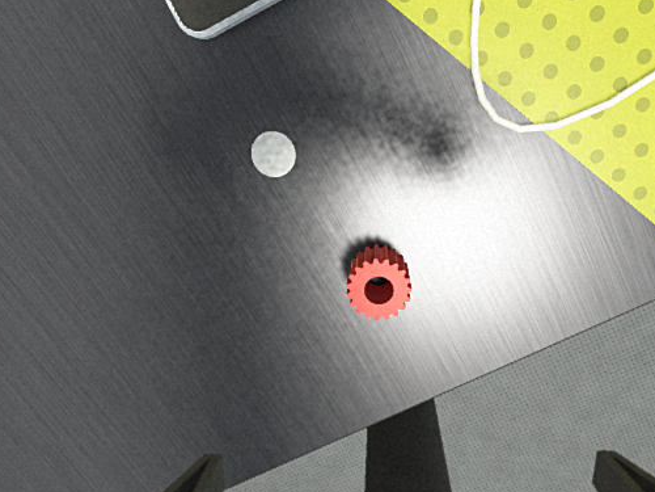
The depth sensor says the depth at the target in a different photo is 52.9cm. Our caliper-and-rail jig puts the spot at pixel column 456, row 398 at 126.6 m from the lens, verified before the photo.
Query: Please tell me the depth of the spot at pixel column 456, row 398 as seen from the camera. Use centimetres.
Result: I think there's been a mix-up: it looks like 126.6cm, not 126.6 m.
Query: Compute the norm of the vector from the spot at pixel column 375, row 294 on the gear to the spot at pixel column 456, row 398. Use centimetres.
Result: approx. 117.1cm
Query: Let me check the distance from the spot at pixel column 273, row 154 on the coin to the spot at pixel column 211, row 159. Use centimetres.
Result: approx. 2.9cm
